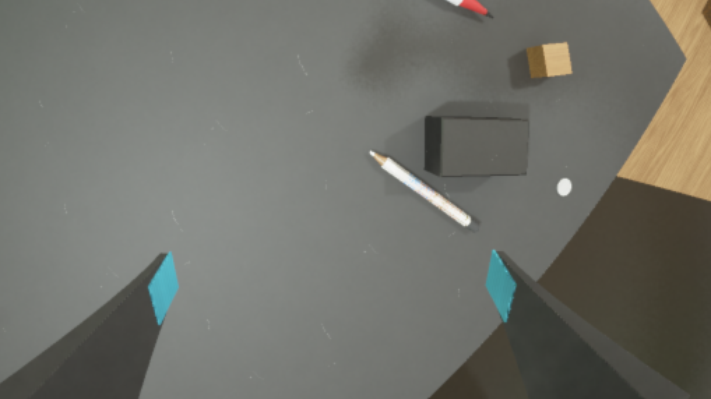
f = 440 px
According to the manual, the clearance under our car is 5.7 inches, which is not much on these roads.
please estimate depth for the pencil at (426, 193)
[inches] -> 15.3
